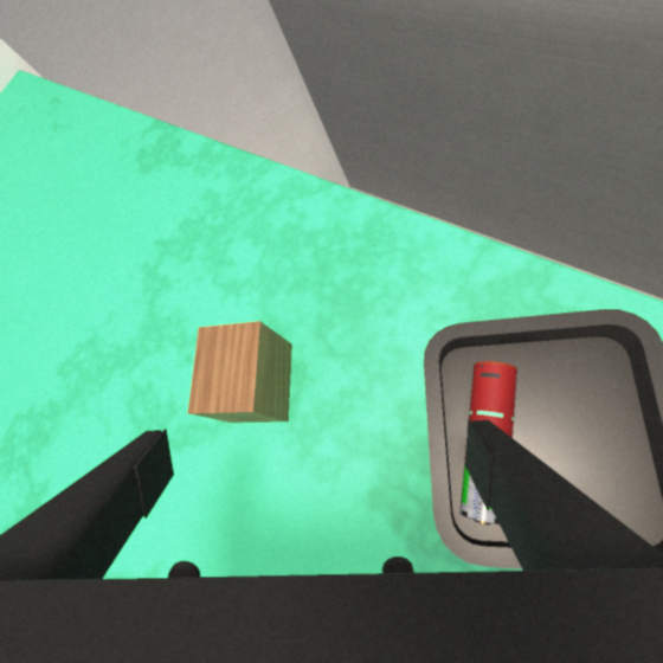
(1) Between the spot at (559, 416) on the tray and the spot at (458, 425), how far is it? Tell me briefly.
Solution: They're about 43 mm apart.
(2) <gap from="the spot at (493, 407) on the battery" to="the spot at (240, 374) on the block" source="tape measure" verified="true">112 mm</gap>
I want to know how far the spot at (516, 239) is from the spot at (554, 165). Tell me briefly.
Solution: It comes to 252 mm.
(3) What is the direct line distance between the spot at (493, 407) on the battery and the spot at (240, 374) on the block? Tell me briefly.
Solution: I get 112 mm.
